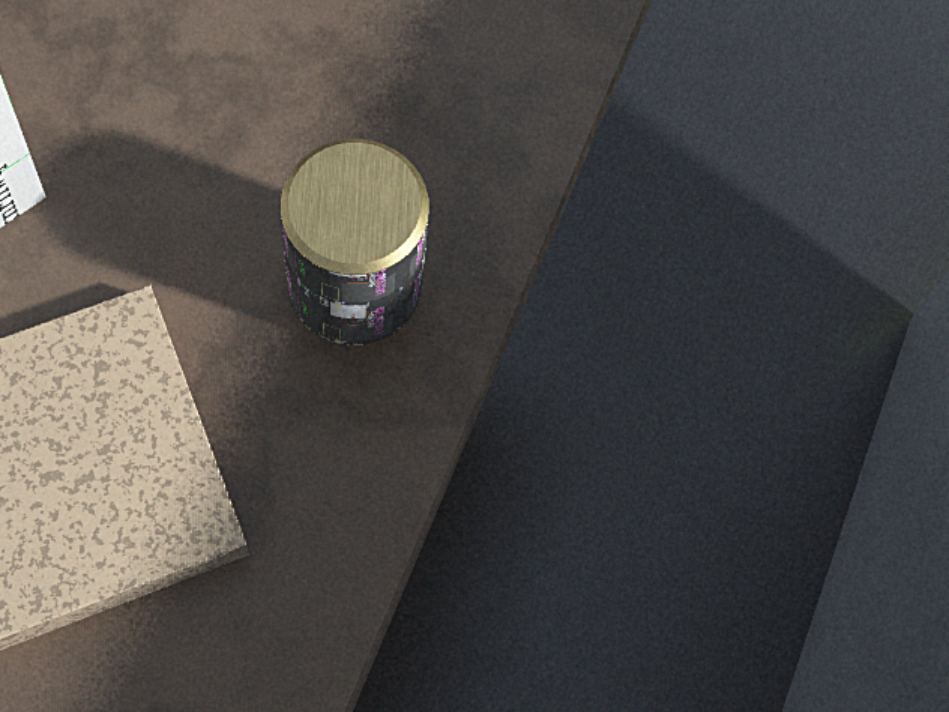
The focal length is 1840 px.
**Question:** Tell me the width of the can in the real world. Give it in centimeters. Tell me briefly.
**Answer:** Looks like 7 centimeters.

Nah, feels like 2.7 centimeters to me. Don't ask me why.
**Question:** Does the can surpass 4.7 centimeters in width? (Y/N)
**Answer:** Y.

